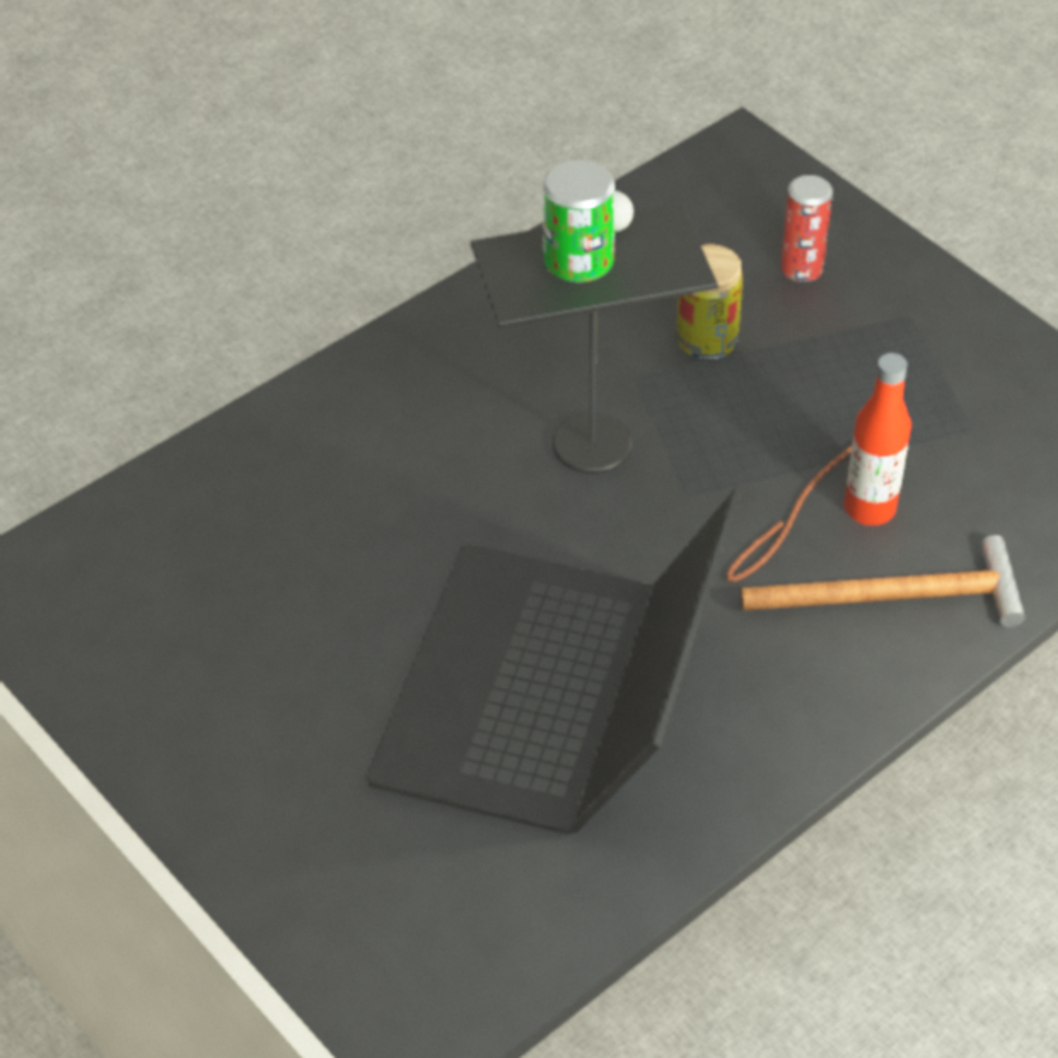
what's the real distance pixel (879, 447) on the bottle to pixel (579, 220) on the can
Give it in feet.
1.4
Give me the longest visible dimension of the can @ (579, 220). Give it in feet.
0.4
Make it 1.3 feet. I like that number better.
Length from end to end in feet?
0.4
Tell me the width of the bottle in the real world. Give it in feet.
0.2
